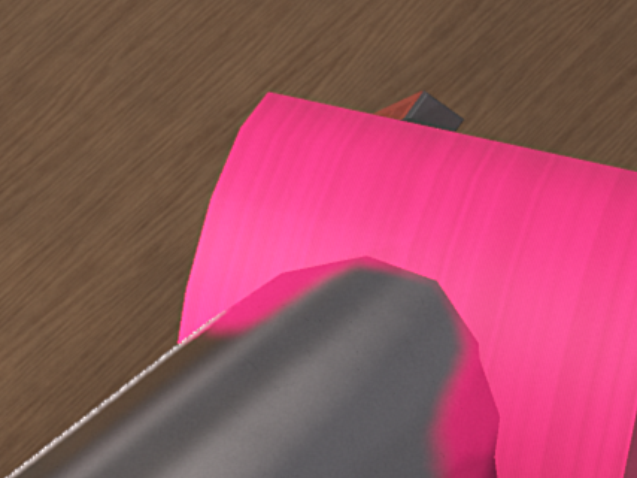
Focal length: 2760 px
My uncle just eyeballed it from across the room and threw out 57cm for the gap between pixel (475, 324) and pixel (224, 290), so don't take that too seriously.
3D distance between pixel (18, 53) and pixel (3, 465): 43cm
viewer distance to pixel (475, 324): 68cm
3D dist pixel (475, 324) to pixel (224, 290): 6cm
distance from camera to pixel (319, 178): 70cm
